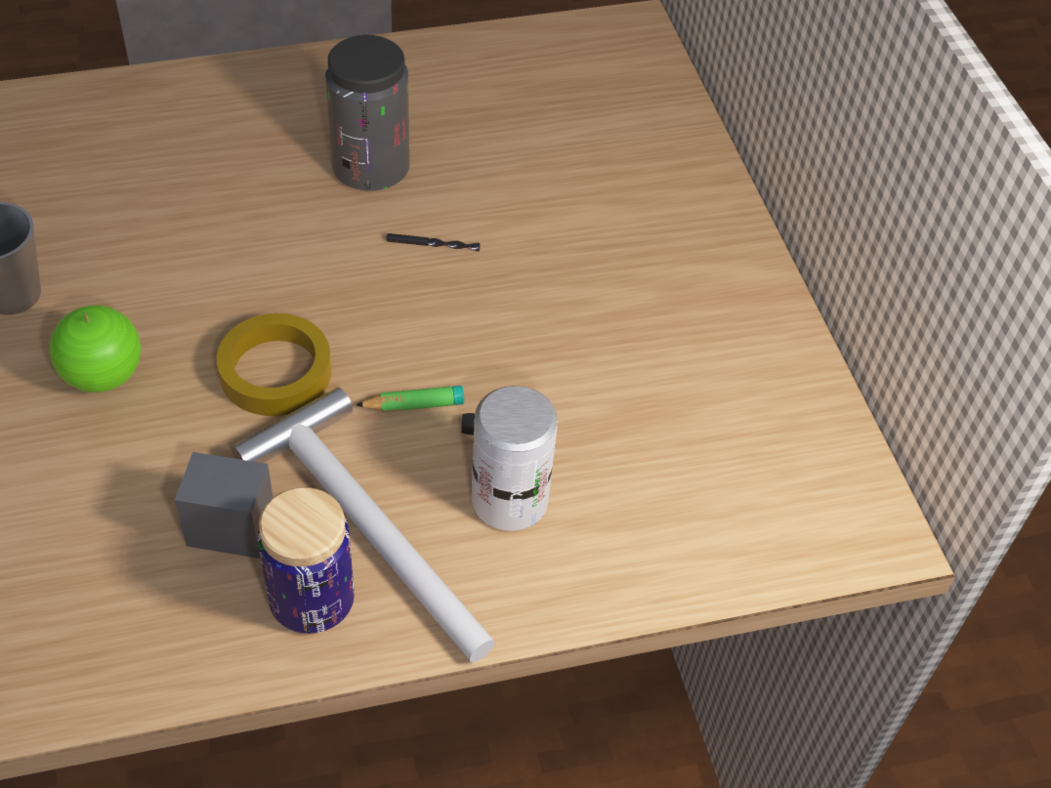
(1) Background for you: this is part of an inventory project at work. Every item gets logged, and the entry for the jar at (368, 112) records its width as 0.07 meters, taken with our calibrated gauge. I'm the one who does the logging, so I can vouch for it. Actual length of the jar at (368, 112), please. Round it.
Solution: 0.14 meters
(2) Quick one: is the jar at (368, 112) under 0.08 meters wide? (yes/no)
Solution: Yes
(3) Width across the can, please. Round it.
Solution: 0.06 meters
